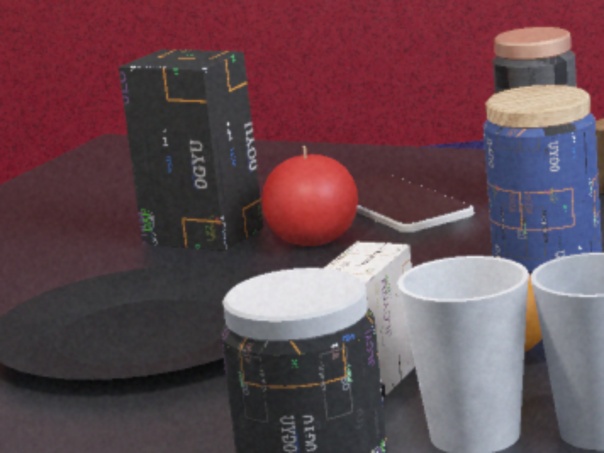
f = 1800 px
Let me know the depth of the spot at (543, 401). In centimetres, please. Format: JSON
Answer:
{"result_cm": 118.6}
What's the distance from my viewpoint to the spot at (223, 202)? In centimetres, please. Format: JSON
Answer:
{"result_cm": 154.5}
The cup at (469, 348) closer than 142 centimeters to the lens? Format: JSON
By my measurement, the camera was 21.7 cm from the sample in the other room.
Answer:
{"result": true}
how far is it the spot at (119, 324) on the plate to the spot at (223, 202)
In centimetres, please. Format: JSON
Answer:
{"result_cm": 19.4}
